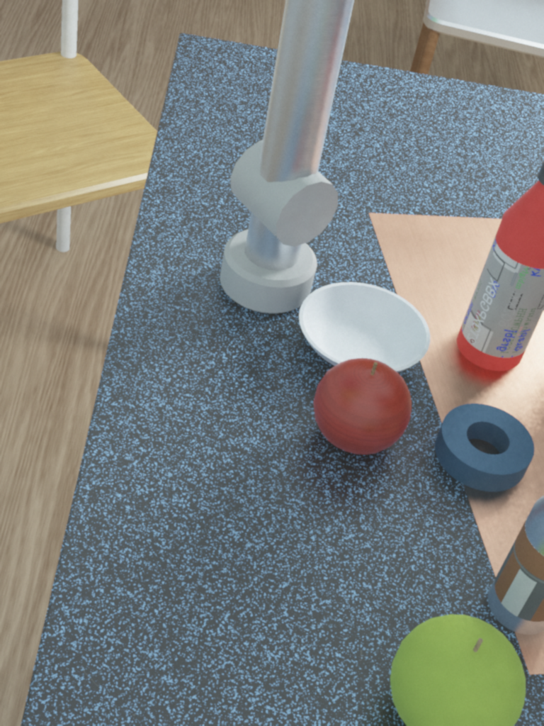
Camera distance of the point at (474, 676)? Depth: 56 centimeters.
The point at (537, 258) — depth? The point at (537, 258) sits about 76.6 centimeters away.
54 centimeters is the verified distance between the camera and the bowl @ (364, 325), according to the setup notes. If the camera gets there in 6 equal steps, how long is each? Going by the figure you gave, it's 9 centimeters.
